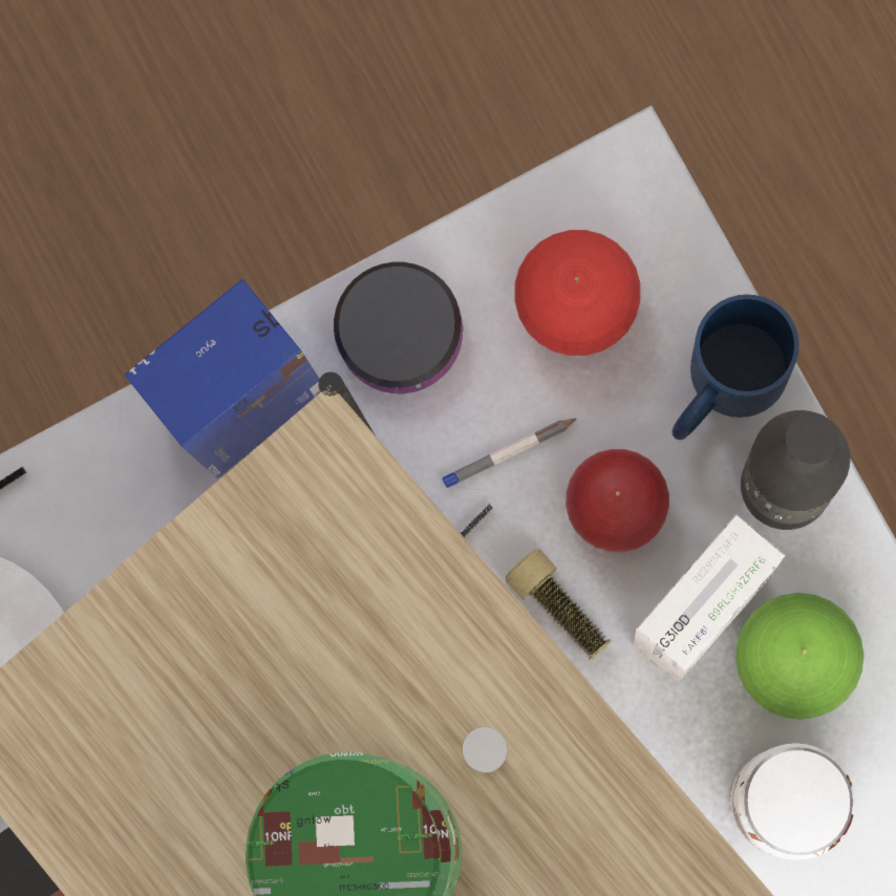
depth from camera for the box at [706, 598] about 1.68 m
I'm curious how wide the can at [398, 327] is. about 0.08 m
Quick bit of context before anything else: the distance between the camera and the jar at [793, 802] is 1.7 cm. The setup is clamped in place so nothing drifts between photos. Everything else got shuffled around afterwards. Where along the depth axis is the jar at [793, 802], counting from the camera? I think there's been a mix-up: it looks like 1.71 m, not 1.7 cm.
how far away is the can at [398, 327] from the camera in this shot about 1.87 m
